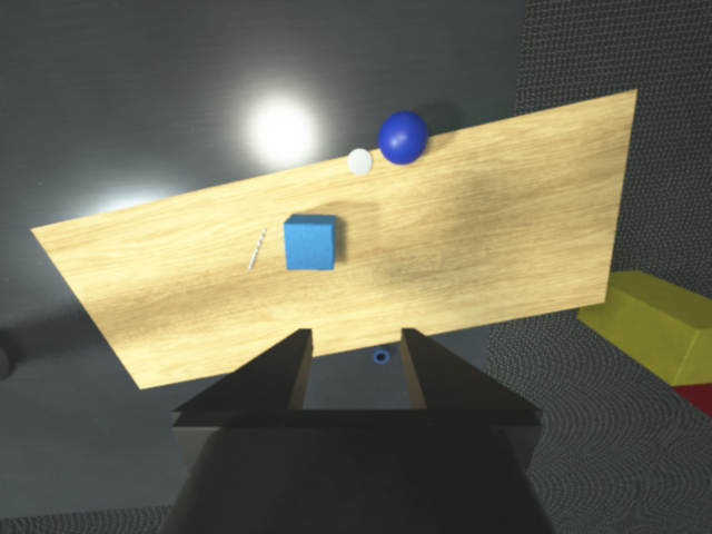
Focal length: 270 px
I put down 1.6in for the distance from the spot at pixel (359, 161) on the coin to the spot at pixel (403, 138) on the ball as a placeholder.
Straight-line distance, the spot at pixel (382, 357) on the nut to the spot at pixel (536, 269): 8.2in.
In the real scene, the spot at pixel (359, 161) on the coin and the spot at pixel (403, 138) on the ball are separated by 2.2in, point to point.
